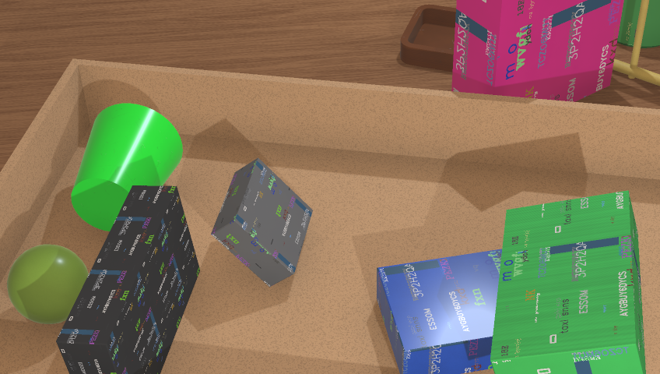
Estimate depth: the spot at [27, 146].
38 inches.
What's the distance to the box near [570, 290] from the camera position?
Around 31 inches.
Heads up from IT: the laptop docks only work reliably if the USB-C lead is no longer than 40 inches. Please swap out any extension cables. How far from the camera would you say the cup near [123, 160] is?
Close to 38 inches.
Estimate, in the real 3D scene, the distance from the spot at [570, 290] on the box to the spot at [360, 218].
My estimate is 10 inches.
